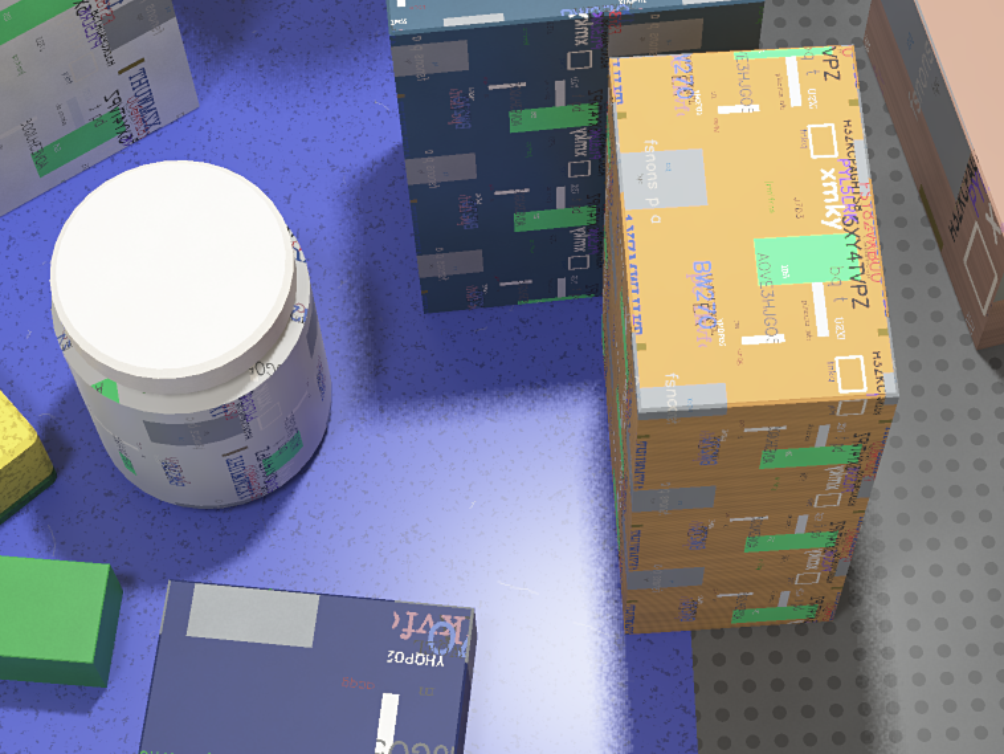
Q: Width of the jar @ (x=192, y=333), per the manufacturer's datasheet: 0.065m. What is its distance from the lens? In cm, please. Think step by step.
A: Physical size = 6.5 cm (from the question)
Edge pixels: (75, 381), (310, 287)
Apparent size = √((310 − 75)² + (381 − 287)²) = 253 px
Focal length ≈ 2570 px
Distance from the camera = focal length × physical size / apparent size = 2570 × 6.5 / 253 = 66.0 cm
